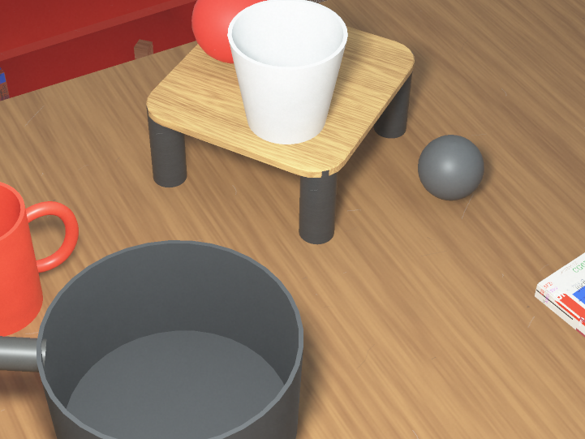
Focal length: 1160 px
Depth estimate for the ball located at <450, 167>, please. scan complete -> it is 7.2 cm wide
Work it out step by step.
True size = 7.2 cm, as given
Endpoints: (418, 167), (483, 167)
Size in pixels = 483 − 418 = 65 px
Distance from the camera = focal length × true size / size in pixels = 1160 × 7.2 / 65 = 128.5 cm
